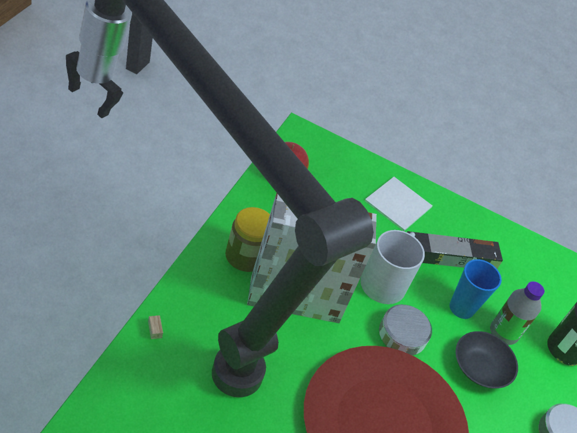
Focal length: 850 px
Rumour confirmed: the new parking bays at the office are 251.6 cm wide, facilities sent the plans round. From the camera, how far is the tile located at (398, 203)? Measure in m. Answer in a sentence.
The camera sees the tile located at (398, 203) at a depth of 1.64m.
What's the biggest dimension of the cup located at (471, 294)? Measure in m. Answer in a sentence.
Along its longest axis, the cup located at (471, 294) measures 0.11m.
